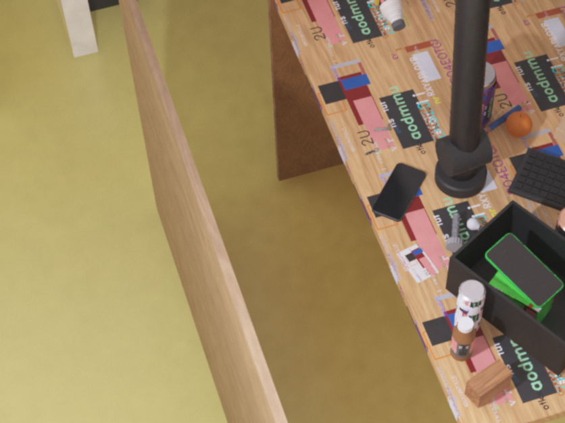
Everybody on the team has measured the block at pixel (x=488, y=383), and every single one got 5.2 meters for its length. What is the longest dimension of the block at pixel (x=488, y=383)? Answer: I think there's been a mix-up: it looks like 0.1 meters, not 5.2 meters.
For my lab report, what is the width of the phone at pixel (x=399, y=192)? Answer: approx. 0.07 meters
